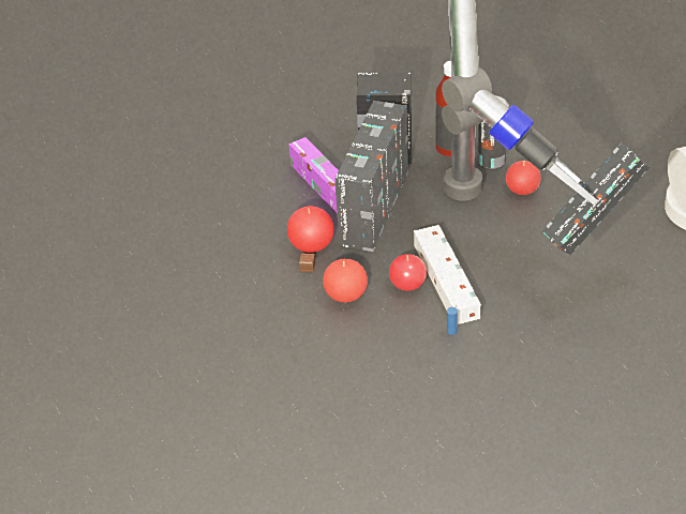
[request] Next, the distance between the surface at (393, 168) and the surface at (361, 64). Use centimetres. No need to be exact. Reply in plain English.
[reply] The vector from the surface at (393, 168) to the surface at (361, 64) has a length of 44 cm.
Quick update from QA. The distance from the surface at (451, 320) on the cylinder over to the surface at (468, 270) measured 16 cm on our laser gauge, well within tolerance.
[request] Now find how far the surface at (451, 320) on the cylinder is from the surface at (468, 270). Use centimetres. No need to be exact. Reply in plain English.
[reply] The distance from the surface at (451, 320) on the cylinder to the surface at (468, 270) is 16 cm.
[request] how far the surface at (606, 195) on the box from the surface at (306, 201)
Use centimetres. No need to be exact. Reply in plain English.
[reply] The vector from the surface at (606, 195) on the box to the surface at (306, 201) has a length of 61 cm.
